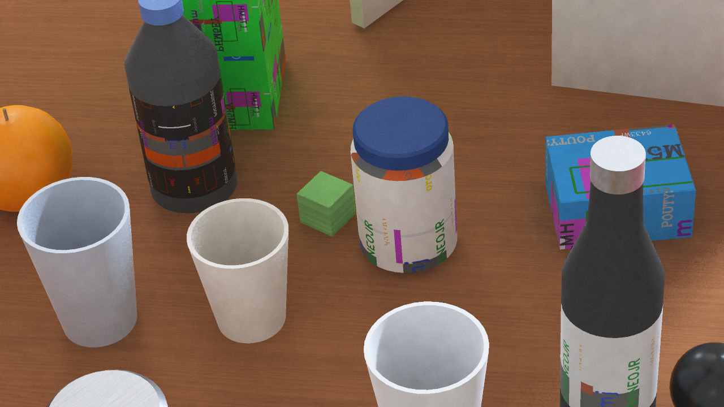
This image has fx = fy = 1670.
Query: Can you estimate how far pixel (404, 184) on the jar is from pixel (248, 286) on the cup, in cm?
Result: 12.6 cm
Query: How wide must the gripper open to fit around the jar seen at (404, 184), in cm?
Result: 6.9 cm
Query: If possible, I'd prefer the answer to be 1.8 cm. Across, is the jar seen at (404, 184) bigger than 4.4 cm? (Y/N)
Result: Y
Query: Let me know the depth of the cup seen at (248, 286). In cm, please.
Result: 110.1 cm
